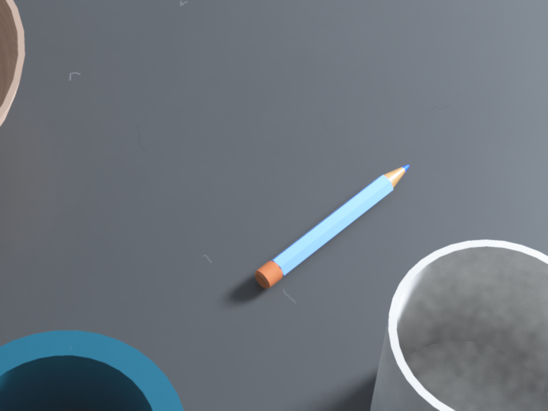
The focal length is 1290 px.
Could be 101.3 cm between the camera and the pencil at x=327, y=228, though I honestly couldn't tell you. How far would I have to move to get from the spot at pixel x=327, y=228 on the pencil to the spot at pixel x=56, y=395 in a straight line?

about 14.4 cm

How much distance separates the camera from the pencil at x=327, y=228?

about 59 cm

